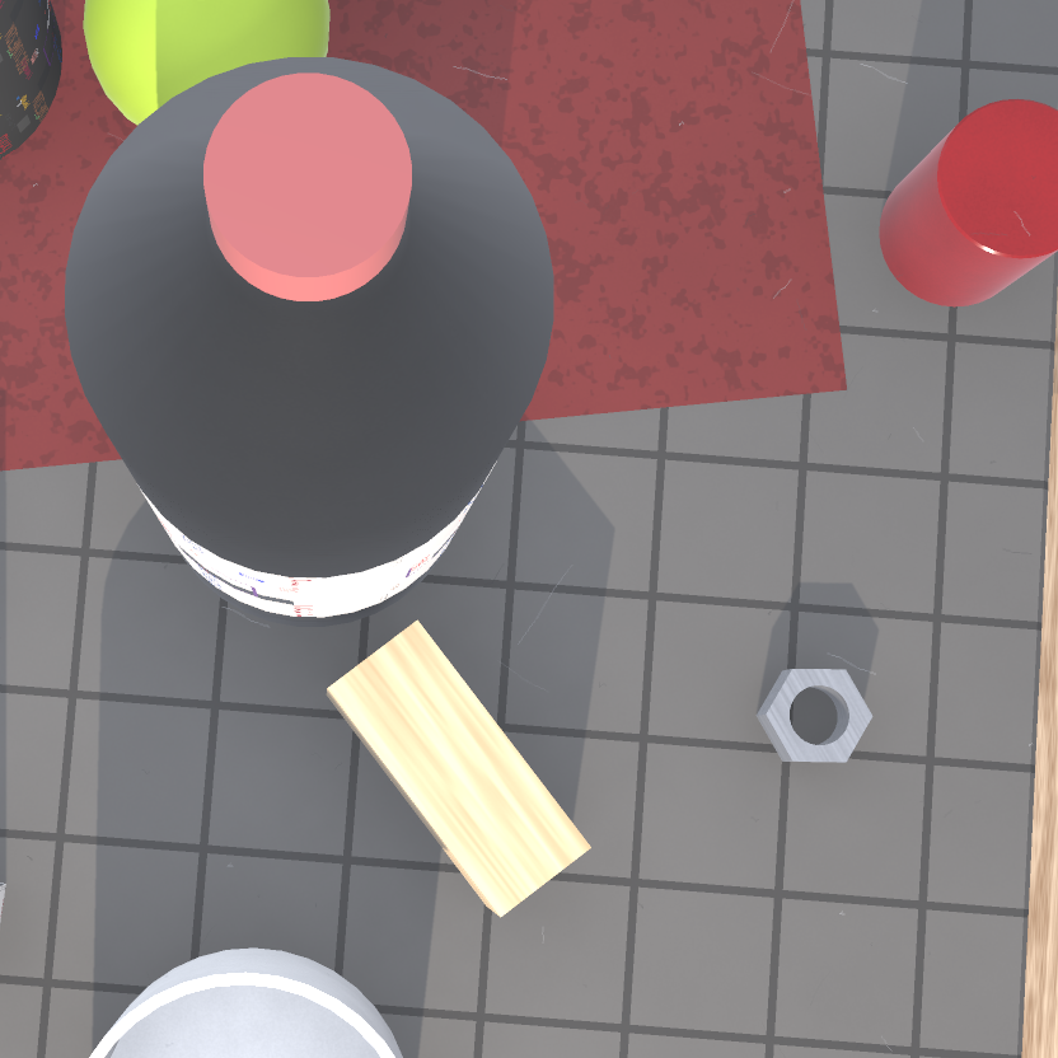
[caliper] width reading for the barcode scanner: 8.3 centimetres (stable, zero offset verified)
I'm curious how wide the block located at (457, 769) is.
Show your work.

Distance ≈ 56.5 cm
Edge pixels: (411, 805), (503, 734)
Size in pixels = √((503 - 411)² + (805 - 734)²) = 116 px
Focal length ≈ 2170 px
True size = distance × size in pixels / focal length = 56.5 × 116 / 2170 = 3.0 cm
